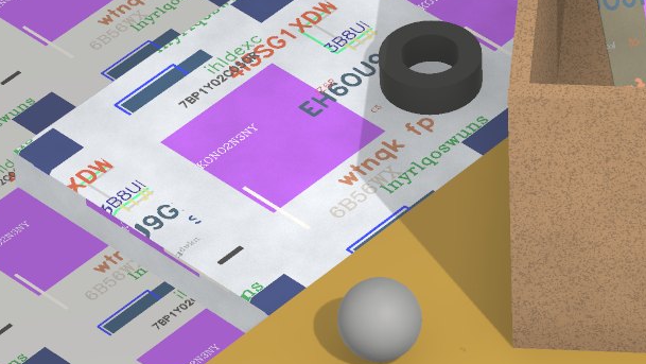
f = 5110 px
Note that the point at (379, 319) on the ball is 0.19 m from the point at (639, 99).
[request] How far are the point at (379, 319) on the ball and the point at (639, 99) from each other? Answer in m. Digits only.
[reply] 0.19
